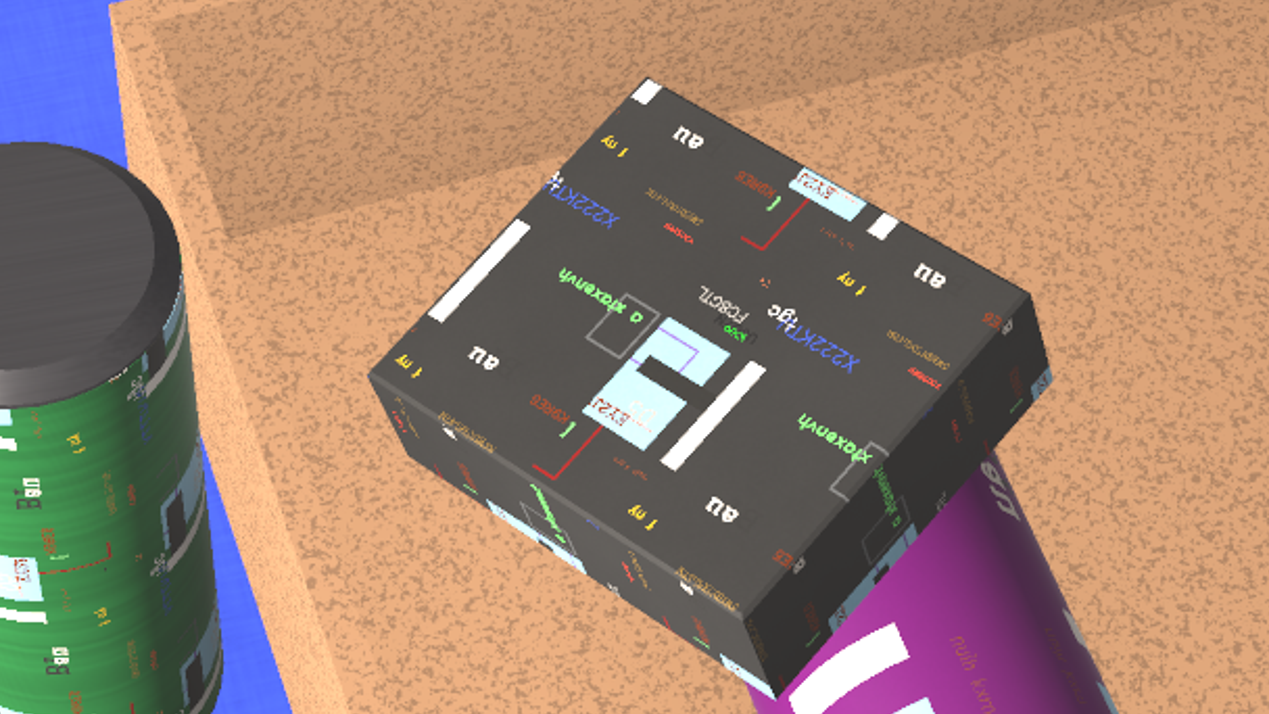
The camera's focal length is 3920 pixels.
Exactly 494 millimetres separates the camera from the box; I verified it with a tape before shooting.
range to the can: 464 millimetres
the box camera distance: 494 millimetres
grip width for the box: 69 millimetres
